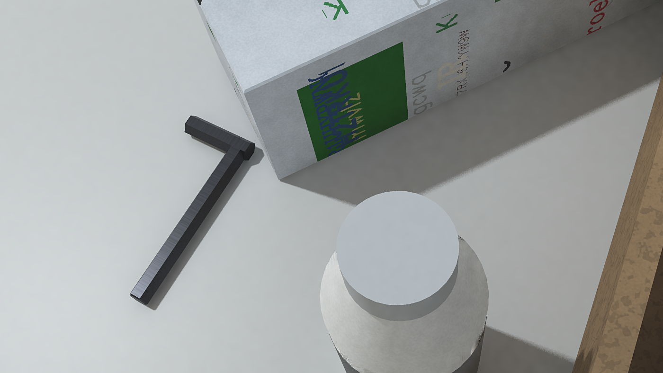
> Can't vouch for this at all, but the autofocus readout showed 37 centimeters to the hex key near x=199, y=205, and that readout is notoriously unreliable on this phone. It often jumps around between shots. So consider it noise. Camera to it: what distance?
33.3 centimeters.
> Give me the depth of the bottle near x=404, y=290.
19.3 centimeters.
